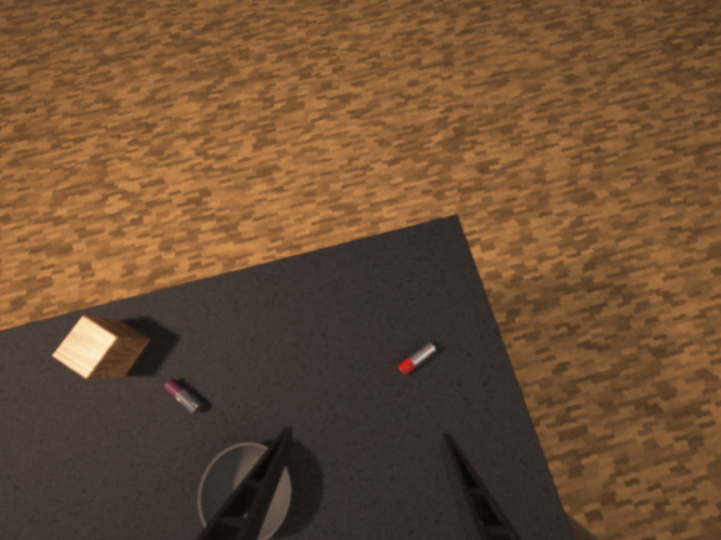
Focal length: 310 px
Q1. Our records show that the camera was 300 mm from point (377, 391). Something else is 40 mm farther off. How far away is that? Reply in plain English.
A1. That comes to 340 mm.

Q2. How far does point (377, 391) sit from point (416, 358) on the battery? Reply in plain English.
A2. A string stretched from point (416, 358) on the battery to point (377, 391) would measure 52 mm.

